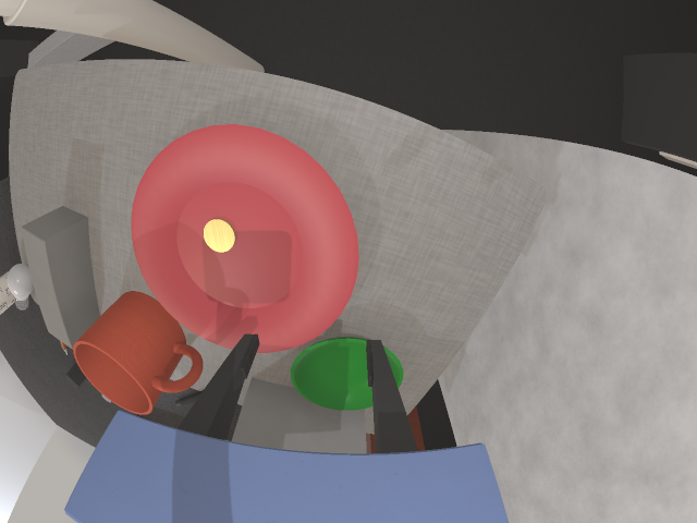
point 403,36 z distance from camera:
0.817 metres
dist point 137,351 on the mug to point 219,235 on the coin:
0.117 metres
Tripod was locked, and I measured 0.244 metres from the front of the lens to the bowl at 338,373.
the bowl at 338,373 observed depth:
0.244 metres
